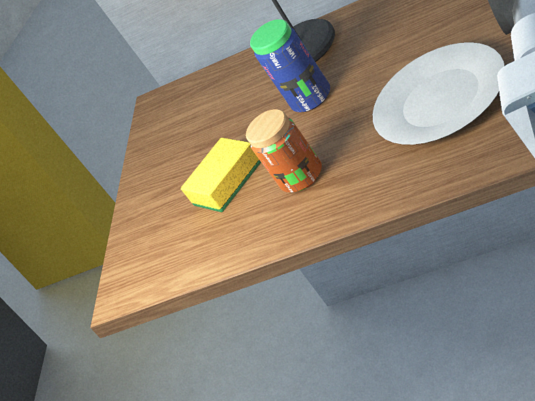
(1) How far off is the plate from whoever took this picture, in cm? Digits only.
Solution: 177
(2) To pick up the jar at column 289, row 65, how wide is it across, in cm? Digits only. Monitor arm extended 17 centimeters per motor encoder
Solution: 7
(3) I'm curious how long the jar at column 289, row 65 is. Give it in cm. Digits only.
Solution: 15
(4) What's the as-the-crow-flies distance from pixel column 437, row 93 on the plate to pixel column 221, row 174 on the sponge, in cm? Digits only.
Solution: 34
